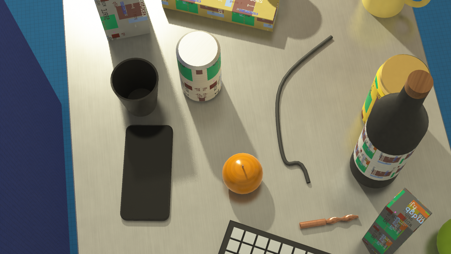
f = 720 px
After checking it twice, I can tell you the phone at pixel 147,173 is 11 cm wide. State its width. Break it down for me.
True size = 11.0 cm (from the question)
There's nothing to calculate: the width is 11.0 cm.
